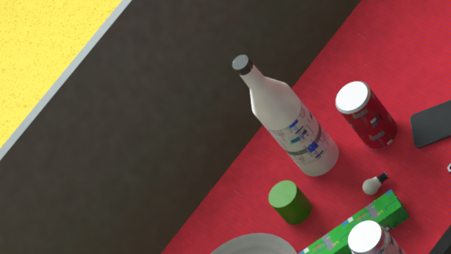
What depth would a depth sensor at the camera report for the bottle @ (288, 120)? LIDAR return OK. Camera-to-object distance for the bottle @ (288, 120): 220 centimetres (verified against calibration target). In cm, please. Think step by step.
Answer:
Depth ~ 220.0 cm (your figure)
No estimate is needed, so the answer is 220.0 cm.
